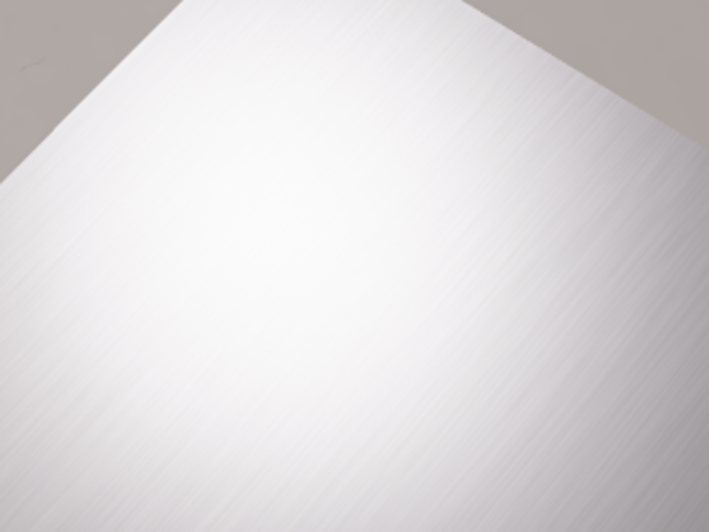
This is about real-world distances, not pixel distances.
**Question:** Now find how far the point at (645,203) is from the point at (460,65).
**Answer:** 7.7cm.

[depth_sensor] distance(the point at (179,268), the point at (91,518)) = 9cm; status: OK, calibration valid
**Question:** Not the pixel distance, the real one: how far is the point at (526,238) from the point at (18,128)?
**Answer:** 19.1cm.

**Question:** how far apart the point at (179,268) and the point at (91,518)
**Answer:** 9cm.

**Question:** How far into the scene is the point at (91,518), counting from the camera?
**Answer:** 36.7cm.

